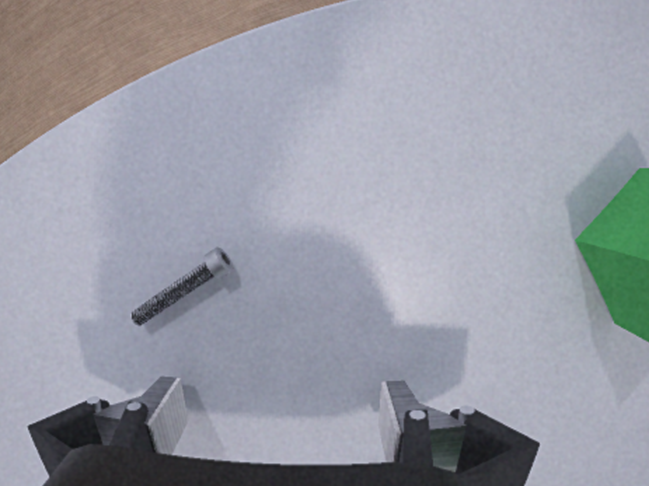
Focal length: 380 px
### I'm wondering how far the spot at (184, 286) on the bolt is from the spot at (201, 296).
approximately 0.4 inches

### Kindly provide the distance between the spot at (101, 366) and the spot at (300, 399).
approximately 3.2 inches

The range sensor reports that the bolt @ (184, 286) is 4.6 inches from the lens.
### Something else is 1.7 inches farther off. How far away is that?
6.3 inches

